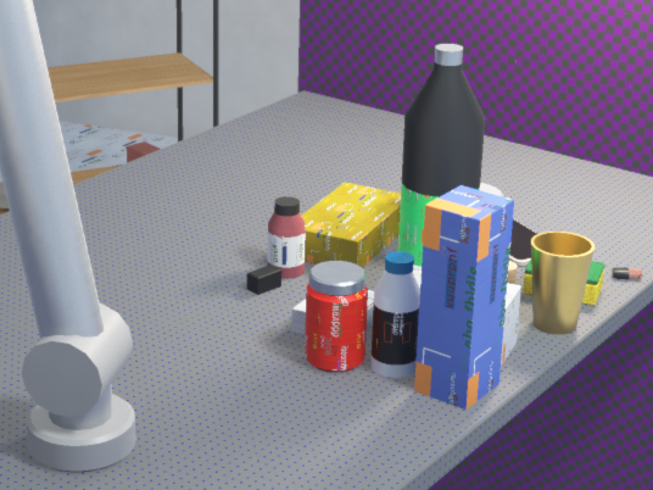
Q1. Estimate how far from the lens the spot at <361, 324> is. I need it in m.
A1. 1.58 m.

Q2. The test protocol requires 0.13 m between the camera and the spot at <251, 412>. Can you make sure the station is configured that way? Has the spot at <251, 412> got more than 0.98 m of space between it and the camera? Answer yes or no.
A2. Yes.

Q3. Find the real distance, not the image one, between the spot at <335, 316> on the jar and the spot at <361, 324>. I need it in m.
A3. 0.03 m.

